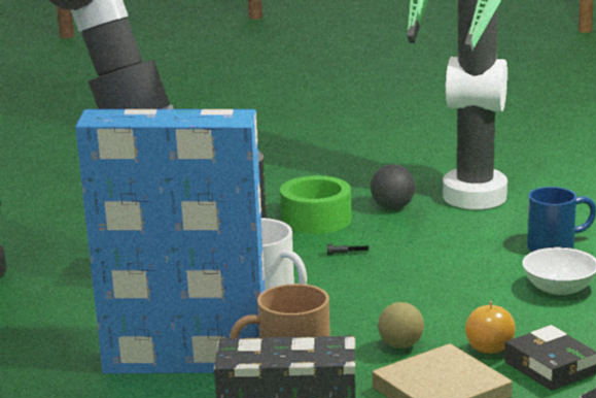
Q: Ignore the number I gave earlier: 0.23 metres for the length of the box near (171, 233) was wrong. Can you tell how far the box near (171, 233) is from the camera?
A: around 1.78 metres
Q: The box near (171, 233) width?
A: around 0.2 metres
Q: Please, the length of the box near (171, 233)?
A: around 0.31 metres
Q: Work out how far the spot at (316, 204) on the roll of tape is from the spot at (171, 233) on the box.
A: around 0.46 metres
